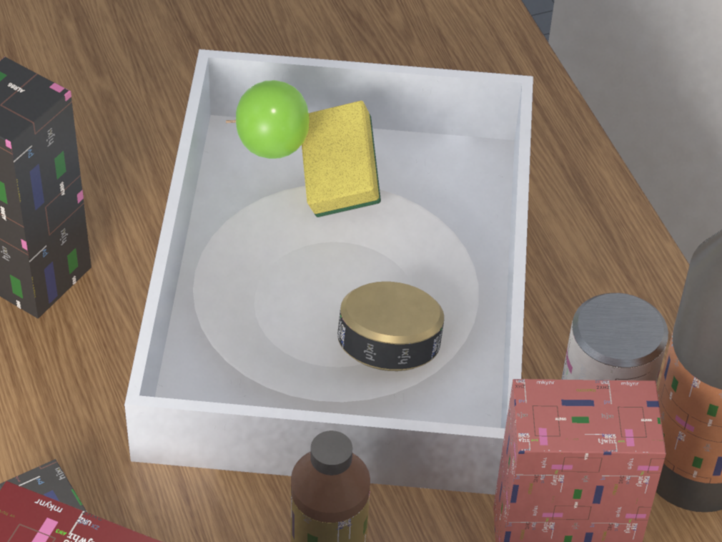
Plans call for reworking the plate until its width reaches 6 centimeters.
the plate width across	24 centimeters
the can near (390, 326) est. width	8 centimeters
